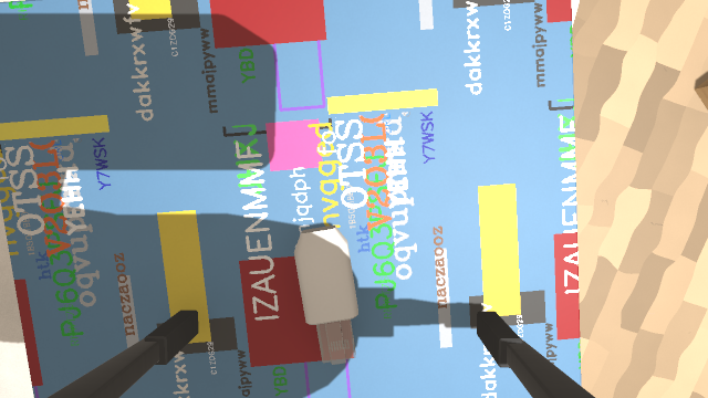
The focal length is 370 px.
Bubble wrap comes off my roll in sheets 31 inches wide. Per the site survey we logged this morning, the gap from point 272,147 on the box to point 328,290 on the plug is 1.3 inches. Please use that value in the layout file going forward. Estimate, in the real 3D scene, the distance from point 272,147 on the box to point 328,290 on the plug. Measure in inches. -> 1.3
